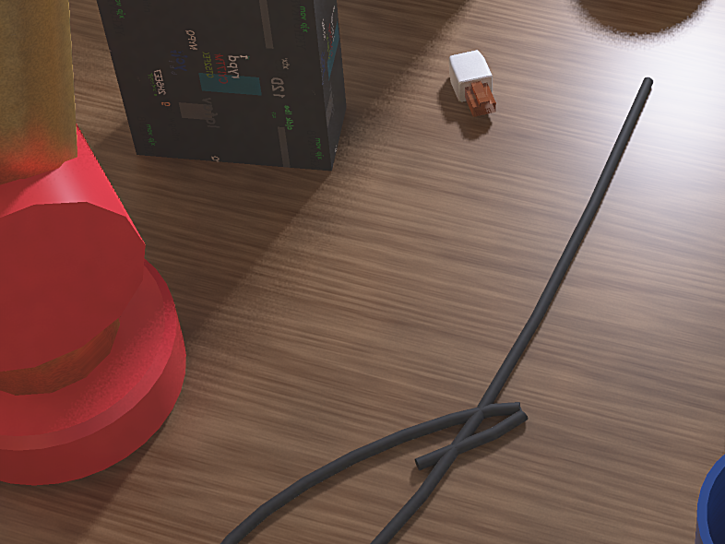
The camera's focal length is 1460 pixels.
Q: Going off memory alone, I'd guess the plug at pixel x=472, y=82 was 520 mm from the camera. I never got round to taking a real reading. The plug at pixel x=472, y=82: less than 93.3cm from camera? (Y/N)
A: Y
